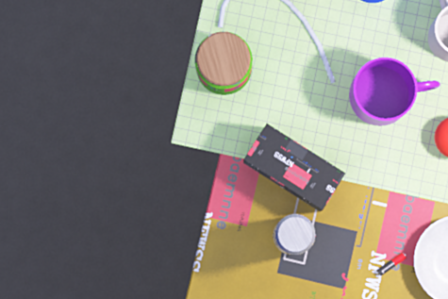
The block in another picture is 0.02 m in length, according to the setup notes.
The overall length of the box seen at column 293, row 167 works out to 0.13 m.
